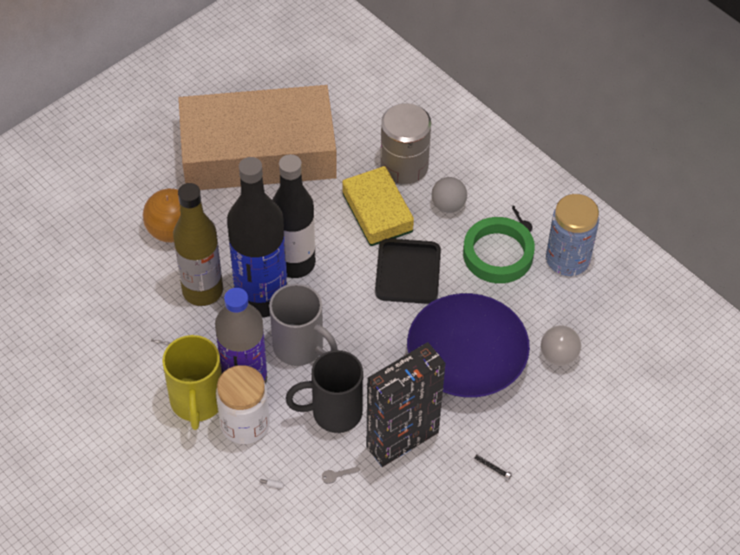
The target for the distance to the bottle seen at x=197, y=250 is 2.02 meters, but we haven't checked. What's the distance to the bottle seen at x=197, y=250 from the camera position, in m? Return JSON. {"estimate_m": 2.15}
